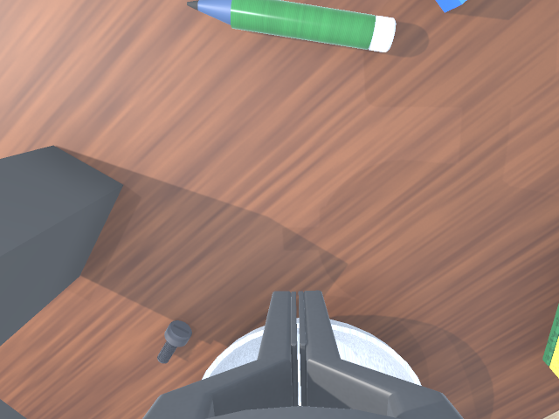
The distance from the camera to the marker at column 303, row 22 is 17 cm.
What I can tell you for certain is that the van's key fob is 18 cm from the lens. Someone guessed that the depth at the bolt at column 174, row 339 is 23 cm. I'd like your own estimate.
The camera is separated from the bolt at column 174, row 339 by 22 cm.
